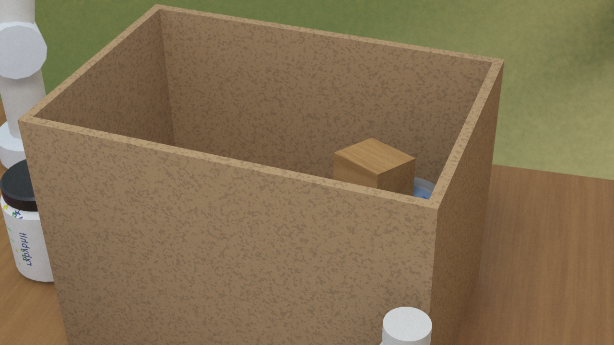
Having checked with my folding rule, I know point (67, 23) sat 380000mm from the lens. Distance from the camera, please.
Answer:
380000mm can't be right. It looks like about 2811mm.
